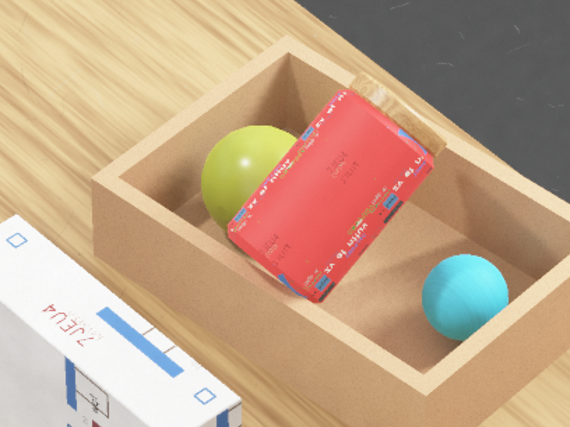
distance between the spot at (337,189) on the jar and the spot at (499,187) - 0.15 m.
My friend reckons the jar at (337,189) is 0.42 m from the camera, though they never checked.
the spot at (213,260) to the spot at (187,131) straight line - 0.13 m.
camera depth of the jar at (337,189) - 2.36 m.
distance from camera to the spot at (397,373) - 2.33 m.
